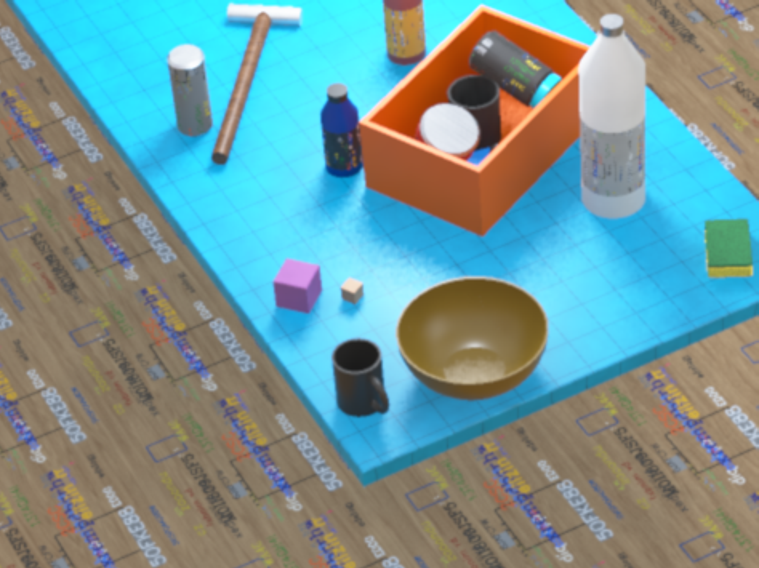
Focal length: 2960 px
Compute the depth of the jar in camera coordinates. Maybe 416 cm.
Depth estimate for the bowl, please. It's roughly 394 cm from the lens.
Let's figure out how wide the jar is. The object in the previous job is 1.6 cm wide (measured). Maybe 6 cm.
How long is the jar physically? It's 12 cm long.
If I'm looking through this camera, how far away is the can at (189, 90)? The camera is 423 cm from the can at (189, 90).
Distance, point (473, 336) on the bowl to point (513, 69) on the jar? Straight line: 44 cm.
